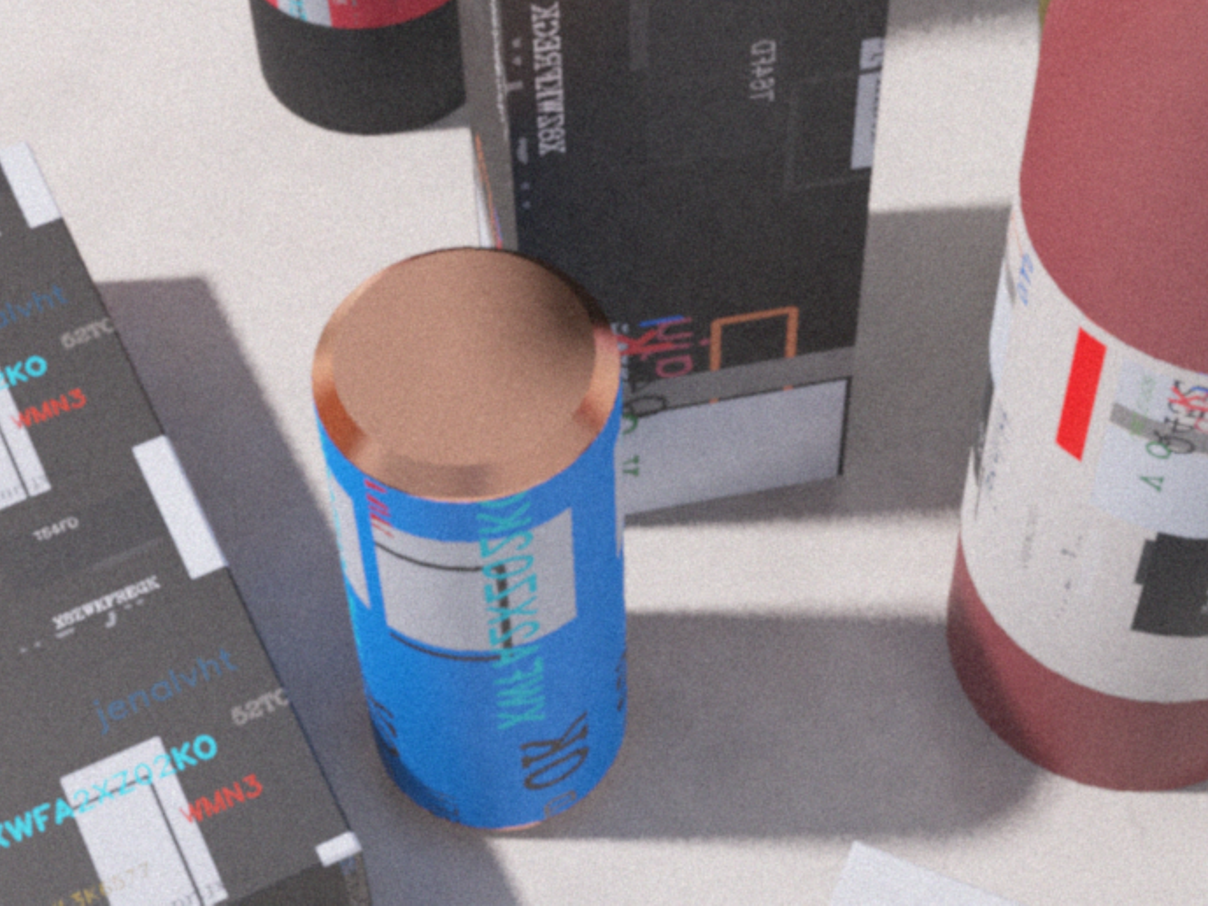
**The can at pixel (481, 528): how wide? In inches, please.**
2 inches

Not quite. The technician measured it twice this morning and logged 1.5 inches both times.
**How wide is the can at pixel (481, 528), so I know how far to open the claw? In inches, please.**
1.5 inches

